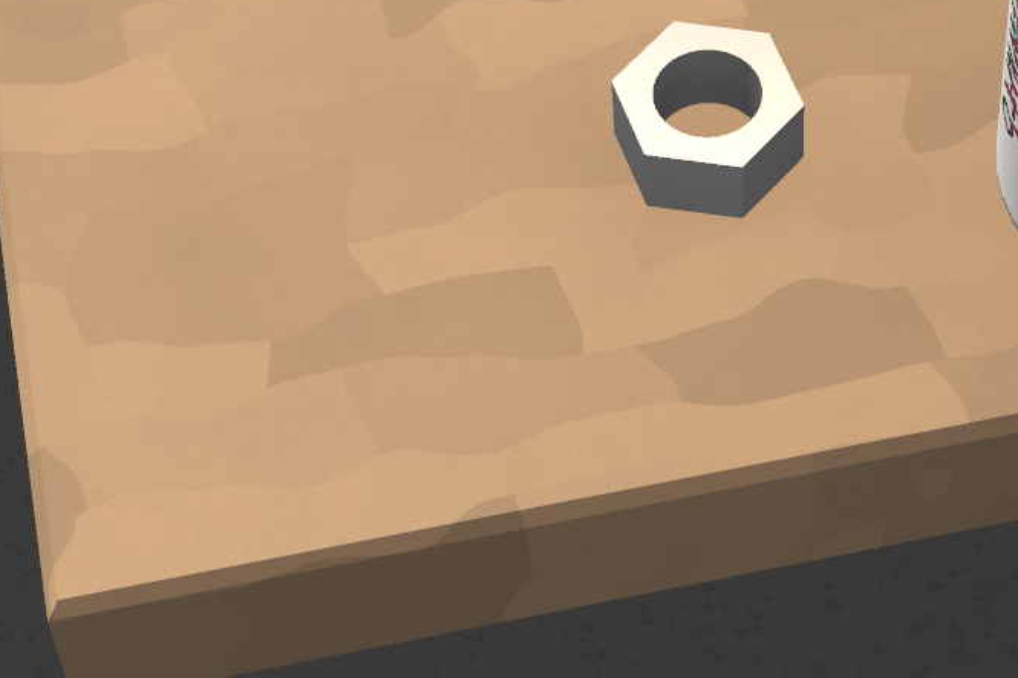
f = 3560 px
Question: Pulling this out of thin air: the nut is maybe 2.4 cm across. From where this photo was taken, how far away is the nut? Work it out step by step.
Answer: Physical size ≈ 2.9 cm
Opposite edges: (612, 107), (802, 131)
Size in the image = √((802 − 612)² + (131 − 107)²) = 192 px
Depth = focal length × physical size / size in the image = 3560 × 2.9 / 192 = 53.8 cm
